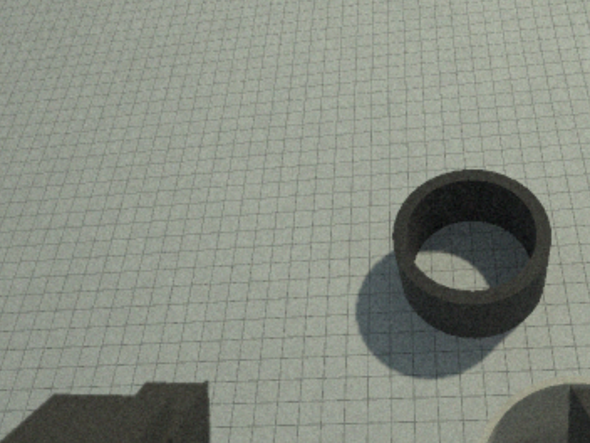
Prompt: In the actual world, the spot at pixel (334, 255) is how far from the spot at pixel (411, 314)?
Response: 0.069m

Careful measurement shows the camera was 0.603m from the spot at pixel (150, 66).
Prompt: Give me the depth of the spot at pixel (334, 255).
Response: 0.452m

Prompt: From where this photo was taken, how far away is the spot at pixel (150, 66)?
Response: 0.603m

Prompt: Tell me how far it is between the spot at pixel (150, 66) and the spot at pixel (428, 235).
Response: 0.311m

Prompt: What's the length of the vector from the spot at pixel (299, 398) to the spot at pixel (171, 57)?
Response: 0.34m

